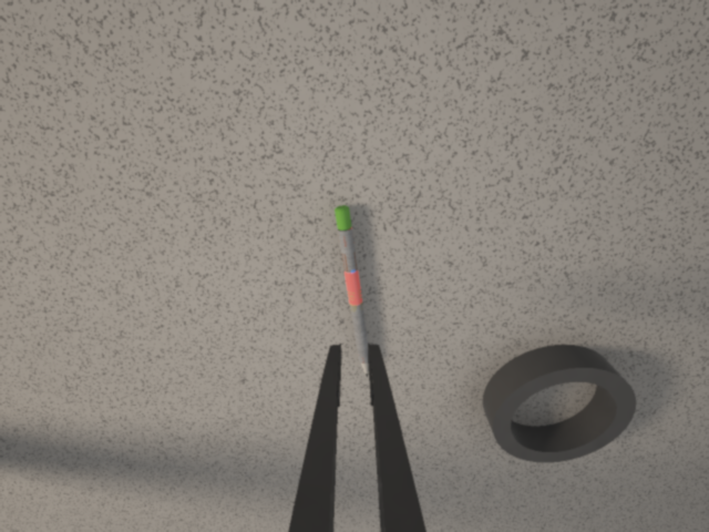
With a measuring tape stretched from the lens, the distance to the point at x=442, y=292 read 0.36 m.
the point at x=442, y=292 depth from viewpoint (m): 0.36
